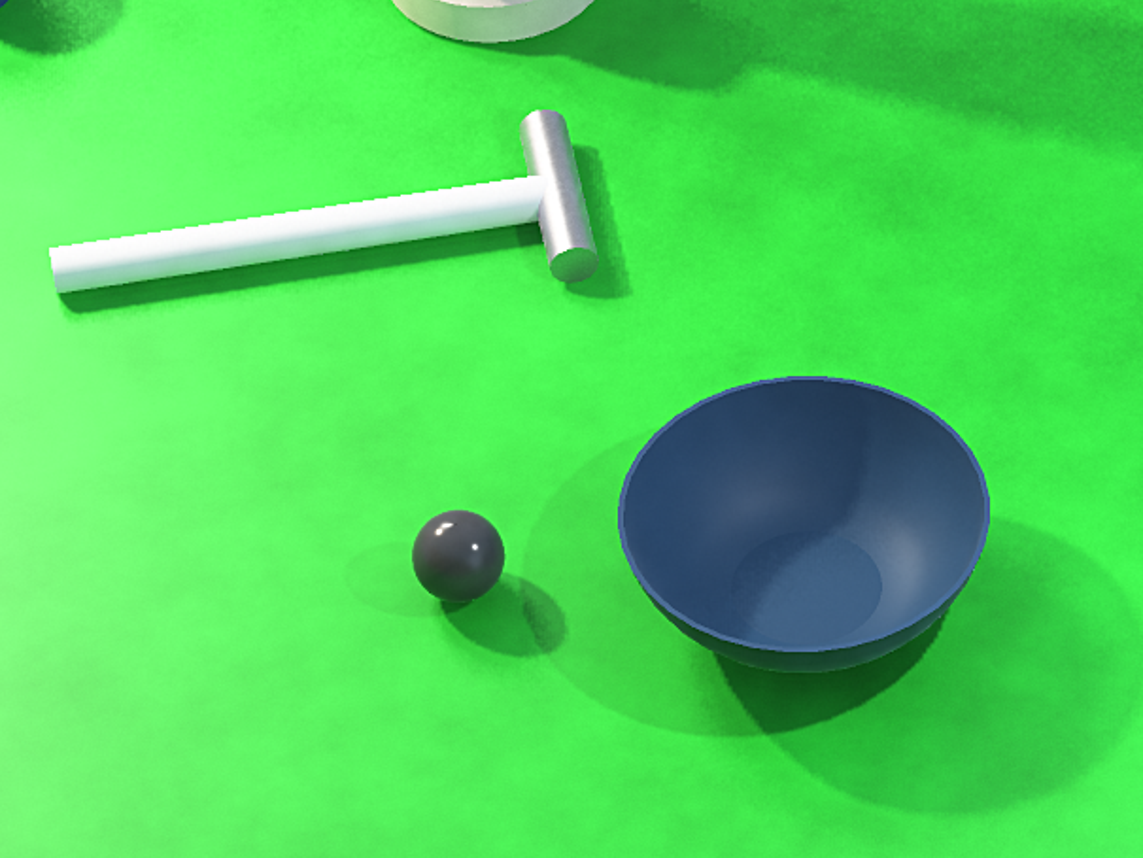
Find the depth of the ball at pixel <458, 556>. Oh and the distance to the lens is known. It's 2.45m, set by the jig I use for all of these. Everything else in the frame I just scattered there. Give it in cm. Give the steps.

Distance = 245.0 cm (as stated)
There's nothing to calculate: the depth is 245.0 cm.
